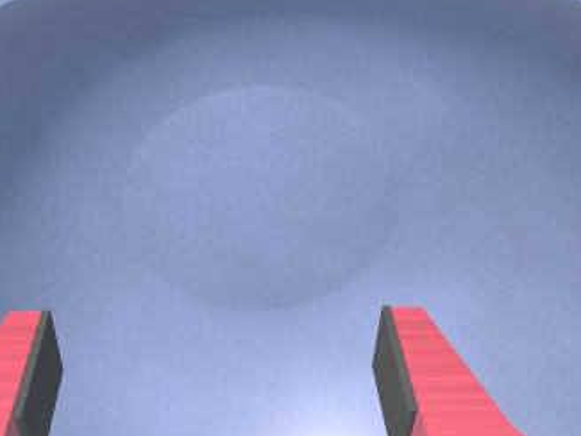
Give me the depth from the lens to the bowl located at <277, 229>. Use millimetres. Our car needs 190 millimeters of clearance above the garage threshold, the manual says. 138 millimetres.
